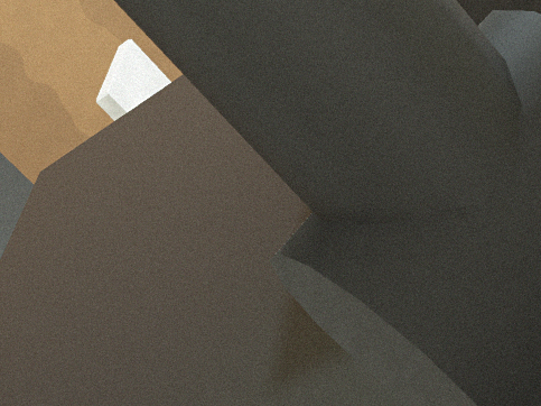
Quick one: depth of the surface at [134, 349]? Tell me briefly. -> 859 mm, roughly.
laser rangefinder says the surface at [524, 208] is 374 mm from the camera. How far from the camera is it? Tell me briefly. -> 374 mm from the camera.
